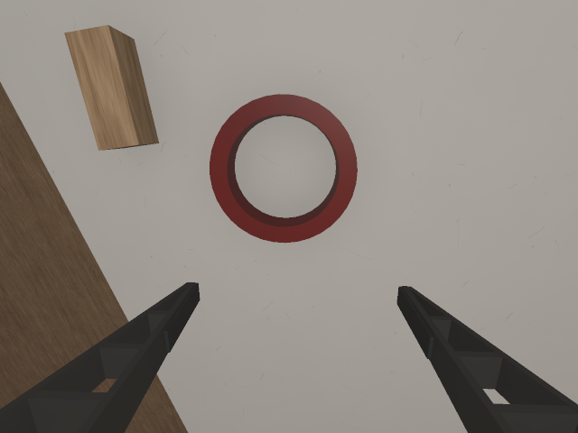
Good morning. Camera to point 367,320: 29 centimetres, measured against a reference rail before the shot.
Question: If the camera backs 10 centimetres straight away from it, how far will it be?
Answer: 39 centimetres.

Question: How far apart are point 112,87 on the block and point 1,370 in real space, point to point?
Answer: Around 205.1 centimetres.

